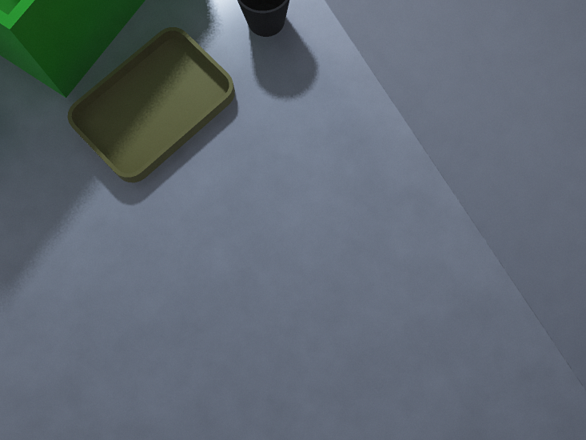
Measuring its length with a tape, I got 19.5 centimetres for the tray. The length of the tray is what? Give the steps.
True size ≈ 19.5 cm, as given
No estimate is needed, so the answer is 19.5 cm.
